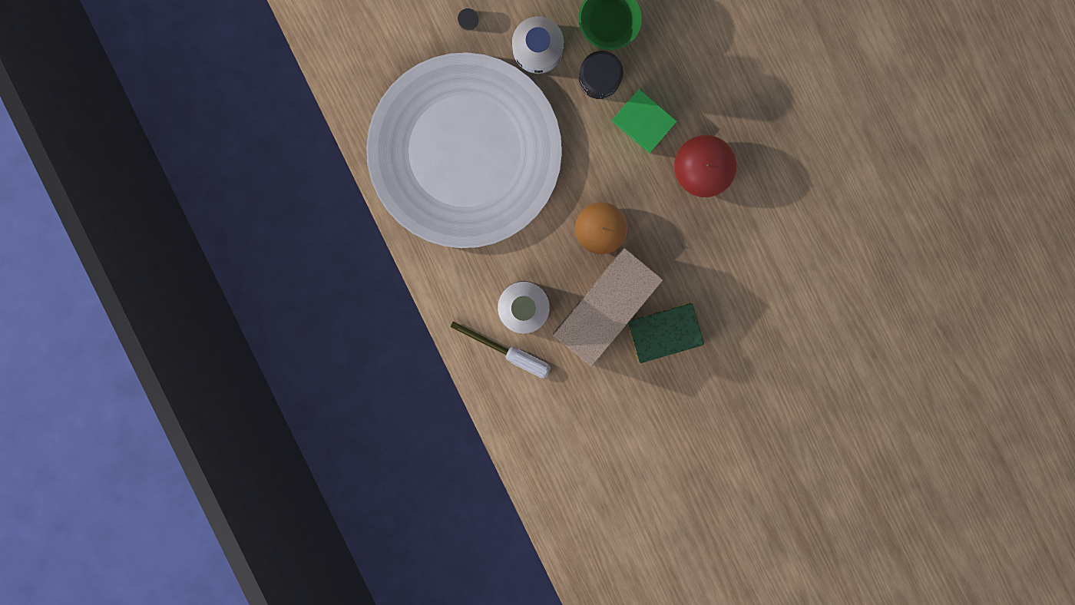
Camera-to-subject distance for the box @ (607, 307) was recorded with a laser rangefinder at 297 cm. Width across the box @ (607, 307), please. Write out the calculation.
Depth ≈ 297.0 cm (as stated)
Edge pixels: (588, 291), (626, 323)
Size in pixels = sqrt((626 - 588)^2 + (323 - 291)^2) = 50 px
Focal length ≈ 2970 px
Actual size = depth * size in pixels / focal length = 297.0 * 50 / 2970 = 5.0 cm
